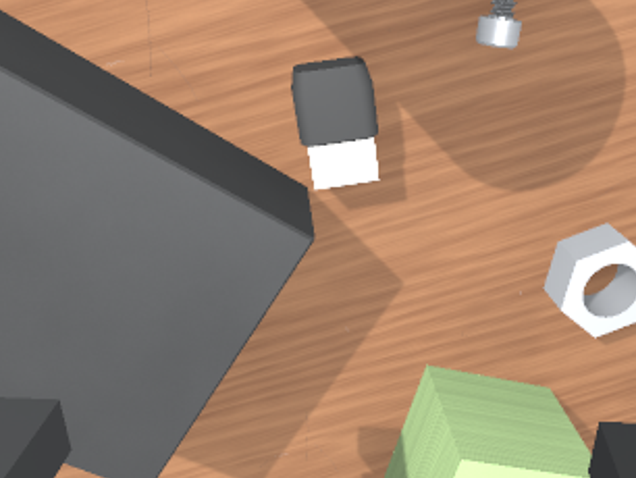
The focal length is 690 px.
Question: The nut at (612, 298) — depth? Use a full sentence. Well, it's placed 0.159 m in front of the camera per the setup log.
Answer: The distance between the lens and the nut at (612, 298) is 0.159 m.

